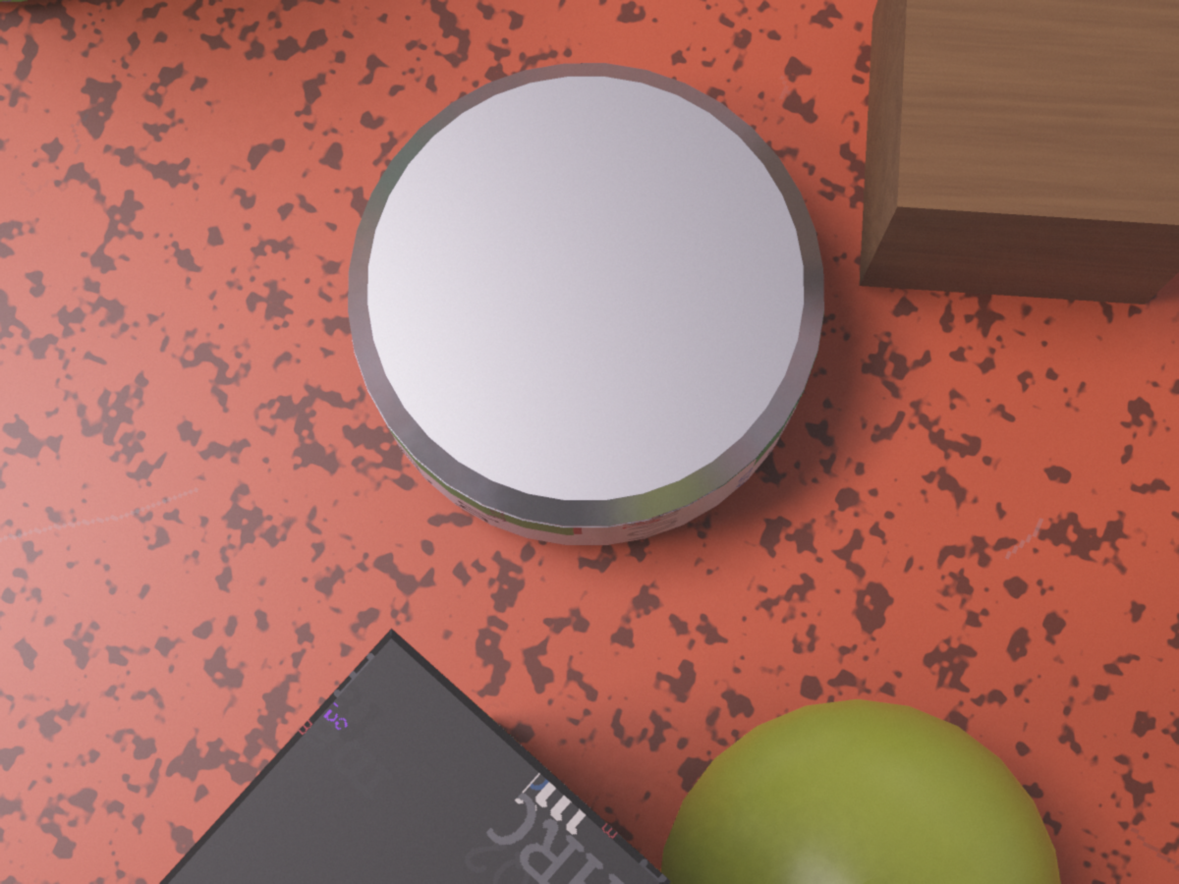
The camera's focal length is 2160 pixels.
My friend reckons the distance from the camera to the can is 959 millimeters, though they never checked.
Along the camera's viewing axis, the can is 380 millimeters out.
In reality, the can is 84 millimeters wide.
